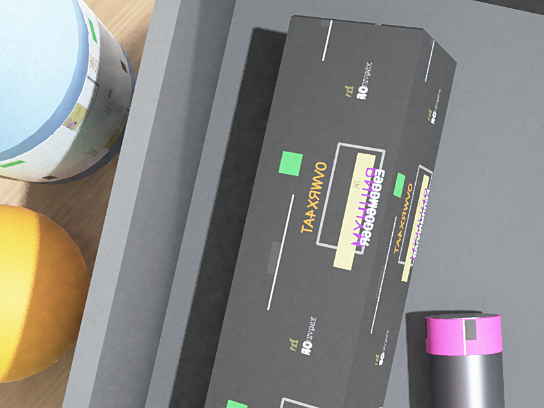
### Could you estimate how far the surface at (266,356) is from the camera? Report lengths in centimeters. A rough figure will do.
About 31 cm.

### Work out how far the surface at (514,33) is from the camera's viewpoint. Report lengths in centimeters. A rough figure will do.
About 36 cm.

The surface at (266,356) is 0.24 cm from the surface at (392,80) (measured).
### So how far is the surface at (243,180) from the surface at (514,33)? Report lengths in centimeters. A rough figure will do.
About 11 cm.

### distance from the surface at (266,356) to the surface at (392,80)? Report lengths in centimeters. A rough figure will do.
0.24 cm can't be right. It looks like about 10 cm.

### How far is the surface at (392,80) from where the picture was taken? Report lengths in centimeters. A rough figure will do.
About 31 cm.

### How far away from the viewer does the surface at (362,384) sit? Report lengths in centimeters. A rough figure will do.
About 31 cm.

